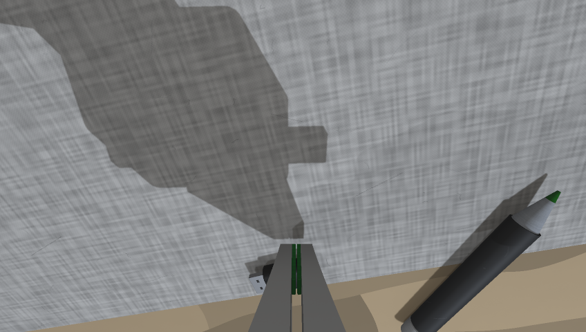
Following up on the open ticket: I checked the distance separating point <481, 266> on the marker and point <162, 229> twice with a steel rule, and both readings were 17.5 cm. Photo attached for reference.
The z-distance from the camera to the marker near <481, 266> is 15.3 cm.
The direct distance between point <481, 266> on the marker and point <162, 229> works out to 17.5 cm.
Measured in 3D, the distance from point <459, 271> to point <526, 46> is 12 cm.
